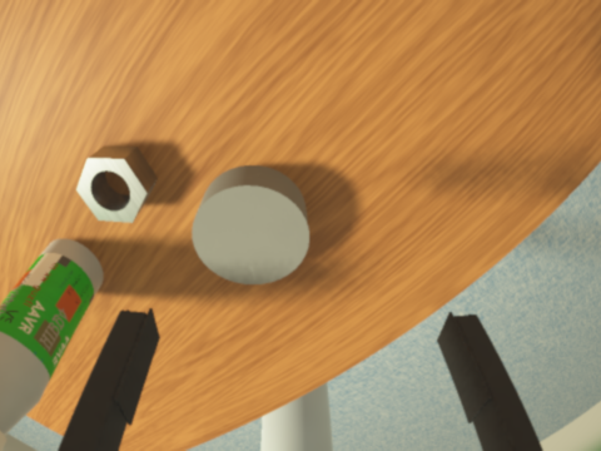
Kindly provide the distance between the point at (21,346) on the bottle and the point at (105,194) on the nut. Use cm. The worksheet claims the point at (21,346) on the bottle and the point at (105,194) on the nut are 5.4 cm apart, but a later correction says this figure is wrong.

A straight line from the point at (21,346) on the bottle to the point at (105,194) on the nut would be 8.3 cm long.

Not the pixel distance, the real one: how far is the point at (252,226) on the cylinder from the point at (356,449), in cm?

A string stretched from the point at (252,226) on the cylinder to the point at (356,449) would measure 268.5 cm.

